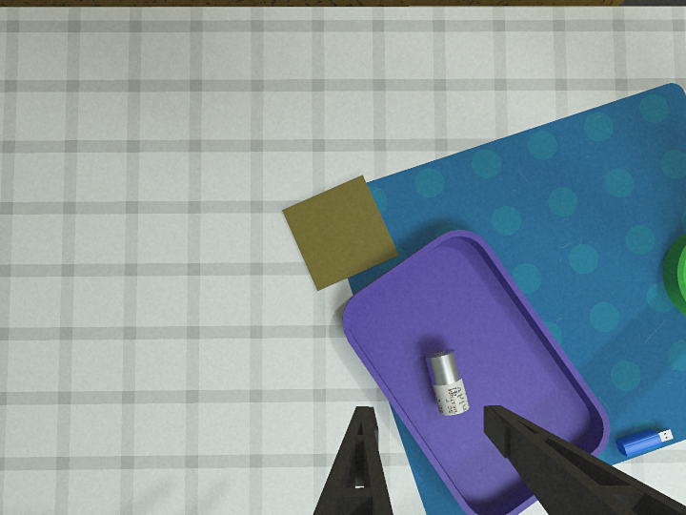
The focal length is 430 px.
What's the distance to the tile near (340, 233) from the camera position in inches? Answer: 15.4
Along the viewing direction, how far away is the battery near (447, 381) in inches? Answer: 14.1
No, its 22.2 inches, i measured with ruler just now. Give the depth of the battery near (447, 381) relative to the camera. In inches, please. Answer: 22.2
